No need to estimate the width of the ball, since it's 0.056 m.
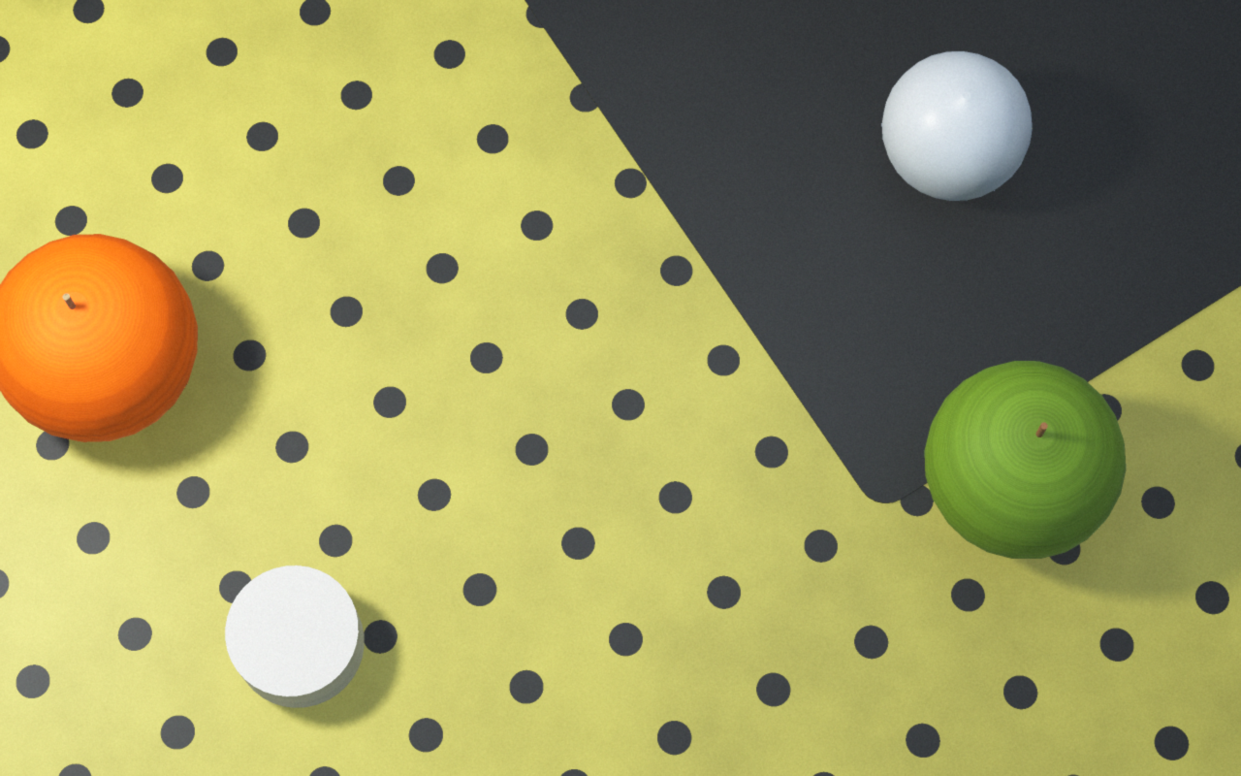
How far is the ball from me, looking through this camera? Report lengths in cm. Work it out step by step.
True size ≈ 5.6 cm (given)
Edges: (882, 126), (1032, 126)
Size in the image = 1032 - 882 = 150 px
Focal length ≈ 2490 px
Depth = focal length * true size / size in the image = 2490 * 5.6 / 150 = 93.0 cm
